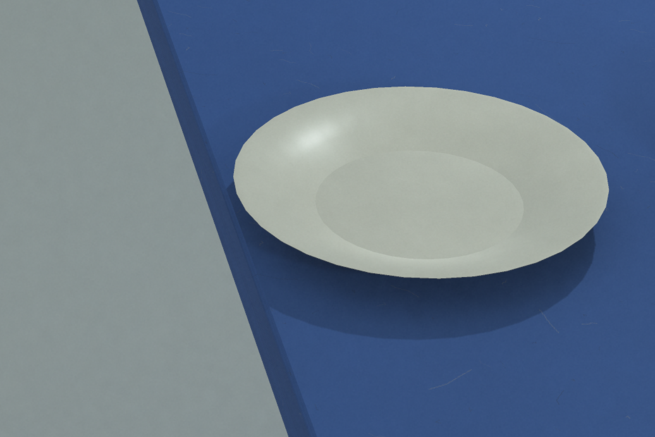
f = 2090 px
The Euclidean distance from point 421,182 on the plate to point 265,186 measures 7 centimeters.
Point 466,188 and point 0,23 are 160.1 centimeters apart.
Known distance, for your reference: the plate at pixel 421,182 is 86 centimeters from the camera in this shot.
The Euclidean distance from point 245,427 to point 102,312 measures 21 centimeters.
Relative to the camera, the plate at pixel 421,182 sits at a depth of 86 centimeters.
